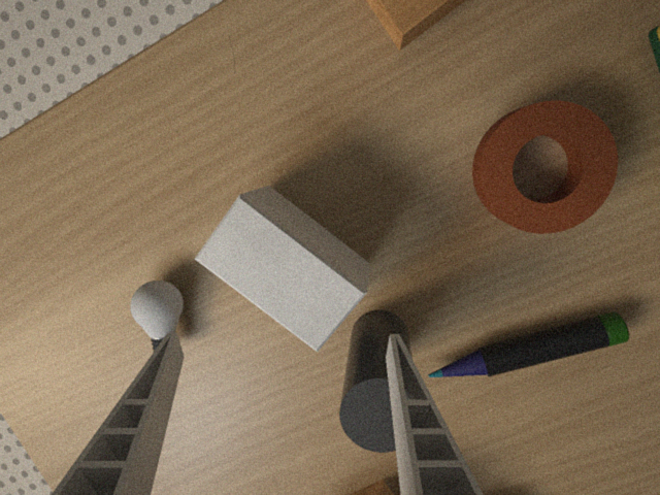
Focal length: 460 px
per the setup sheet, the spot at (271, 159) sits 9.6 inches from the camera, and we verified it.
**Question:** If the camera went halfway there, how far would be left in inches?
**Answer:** 4.8 inches

